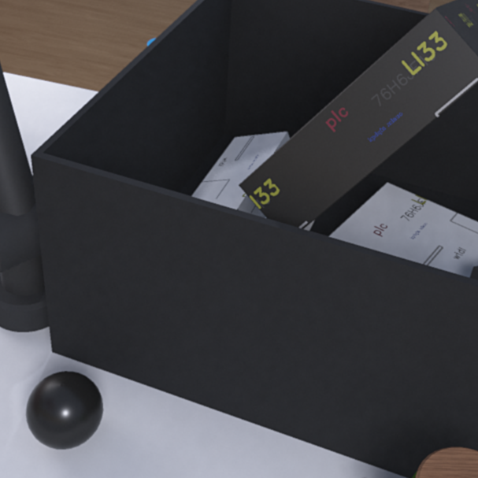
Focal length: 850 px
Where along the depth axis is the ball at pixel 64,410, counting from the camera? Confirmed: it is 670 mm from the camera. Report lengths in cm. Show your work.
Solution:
Depth = 67.0 cm, as given
So the depth is 67.0 cm.
